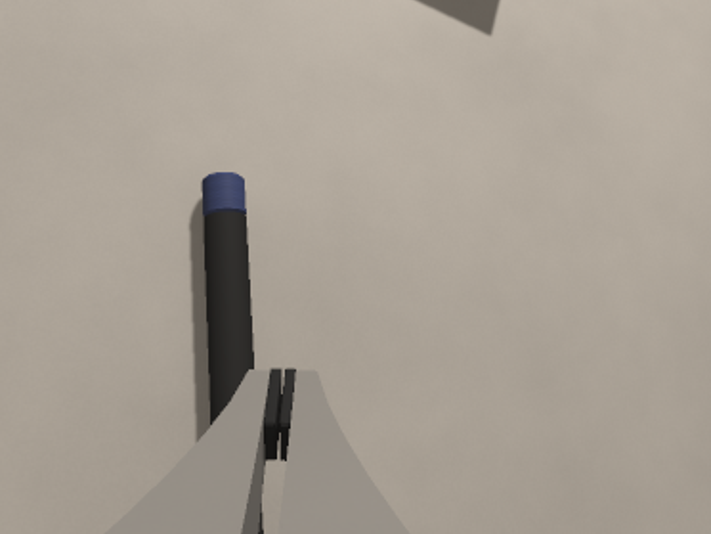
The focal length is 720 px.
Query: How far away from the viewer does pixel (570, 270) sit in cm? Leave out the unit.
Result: 24.1
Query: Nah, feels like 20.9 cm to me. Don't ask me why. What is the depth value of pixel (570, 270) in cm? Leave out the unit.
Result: 24.1
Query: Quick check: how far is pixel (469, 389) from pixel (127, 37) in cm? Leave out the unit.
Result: 14.6
